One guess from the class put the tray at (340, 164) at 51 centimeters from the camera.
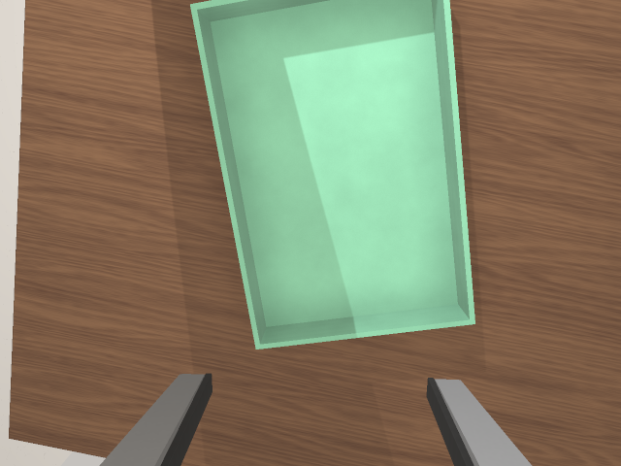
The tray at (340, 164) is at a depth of 40.3 centimeters.
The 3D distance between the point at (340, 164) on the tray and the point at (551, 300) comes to 24.3 centimeters.
